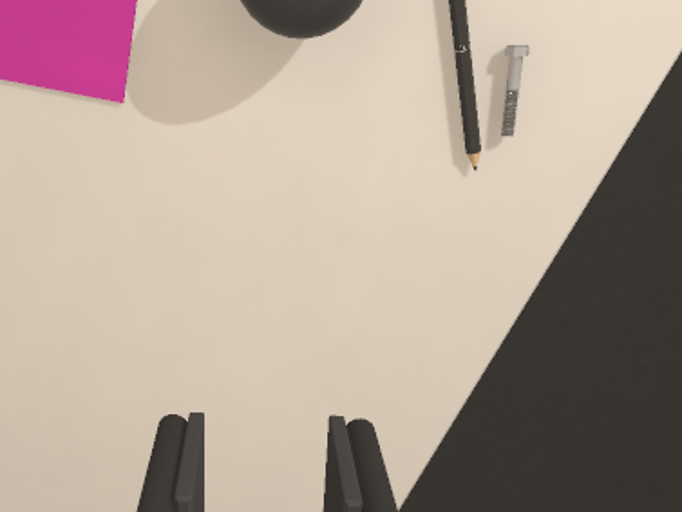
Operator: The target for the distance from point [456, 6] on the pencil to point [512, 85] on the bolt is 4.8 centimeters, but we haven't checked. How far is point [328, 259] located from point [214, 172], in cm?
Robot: 7.2 centimeters.
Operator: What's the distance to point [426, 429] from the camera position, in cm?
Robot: 41.8 centimeters.
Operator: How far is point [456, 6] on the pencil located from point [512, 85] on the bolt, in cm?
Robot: 4.4 centimeters.
